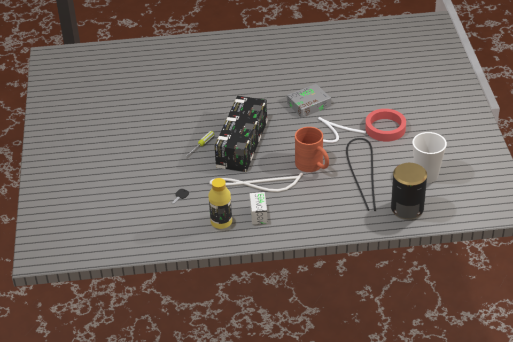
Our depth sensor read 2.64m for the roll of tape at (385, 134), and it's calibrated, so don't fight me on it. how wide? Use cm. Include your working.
Distance from the camera ≈ 264.0 cm (given)
Opposite edges: (365, 125), (405, 125)
Size in the image = 405 − 365 = 40 px
Focal length ≈ 1090 px
True size = distance from the camera × size in the image ÷ focal length = 264.0 × 40 ÷ 1090 = 9.7 cm
